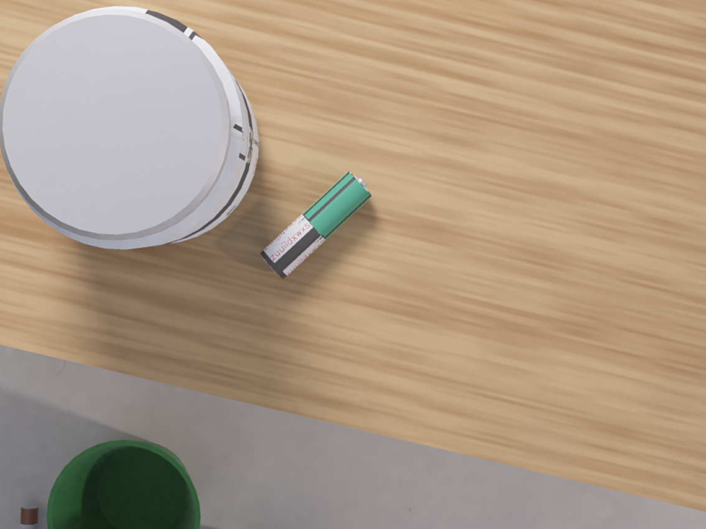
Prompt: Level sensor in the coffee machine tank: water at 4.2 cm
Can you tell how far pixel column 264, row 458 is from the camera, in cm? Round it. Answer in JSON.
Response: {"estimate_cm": 96}

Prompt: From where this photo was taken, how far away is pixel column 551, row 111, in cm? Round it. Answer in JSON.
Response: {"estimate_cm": 65}

